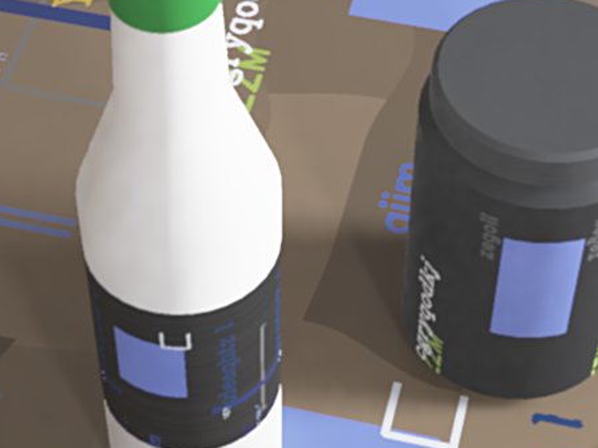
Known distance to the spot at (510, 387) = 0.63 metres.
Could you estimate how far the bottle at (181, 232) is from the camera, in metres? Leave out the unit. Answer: 0.5
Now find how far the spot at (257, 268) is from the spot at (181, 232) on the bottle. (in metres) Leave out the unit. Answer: 0.034
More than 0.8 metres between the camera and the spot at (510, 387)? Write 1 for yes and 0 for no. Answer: 0
